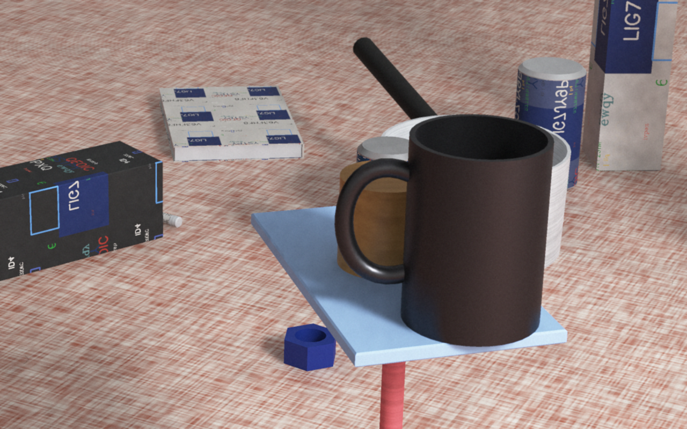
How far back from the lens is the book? 1.881 m
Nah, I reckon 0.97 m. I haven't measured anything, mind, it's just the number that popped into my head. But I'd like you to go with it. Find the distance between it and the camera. 1.881 m
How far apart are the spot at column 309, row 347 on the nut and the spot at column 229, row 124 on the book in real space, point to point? 0.542 m
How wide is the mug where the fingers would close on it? 0.108 m
